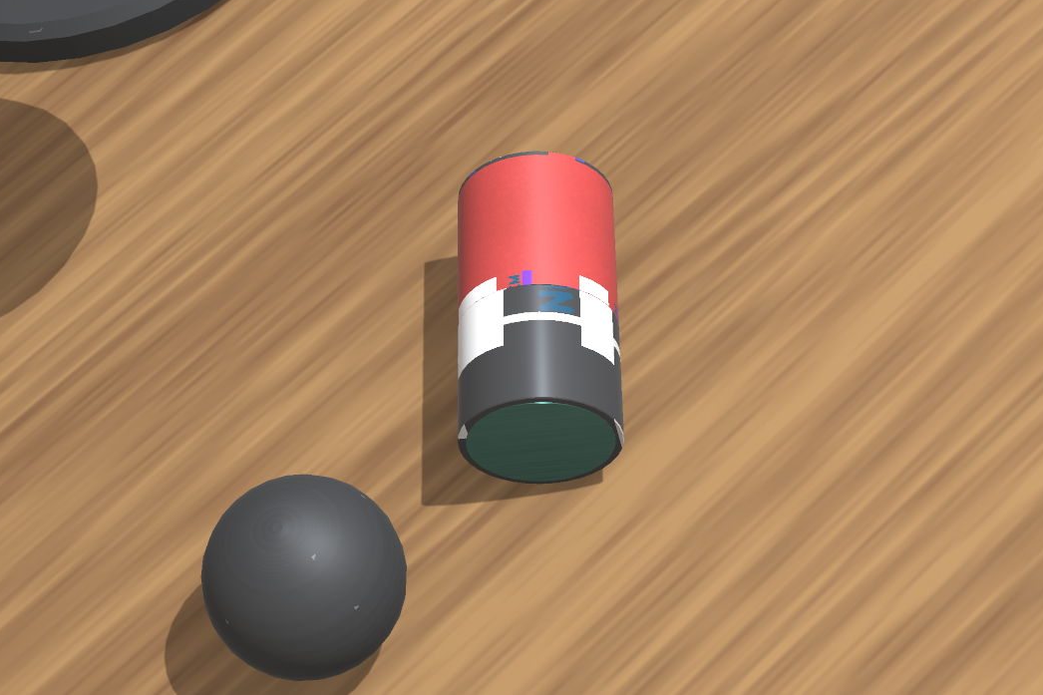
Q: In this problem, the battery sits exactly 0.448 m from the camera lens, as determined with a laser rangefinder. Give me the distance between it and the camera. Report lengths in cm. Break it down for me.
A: Depth ≈ 44.8 cm (as stated)
There's nothing to calculate: the depth is 44.8 cm.
